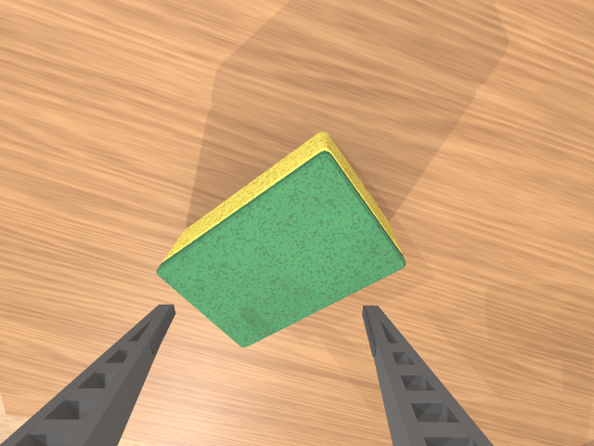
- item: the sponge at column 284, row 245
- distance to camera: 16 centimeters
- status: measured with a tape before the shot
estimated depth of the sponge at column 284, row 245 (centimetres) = 16
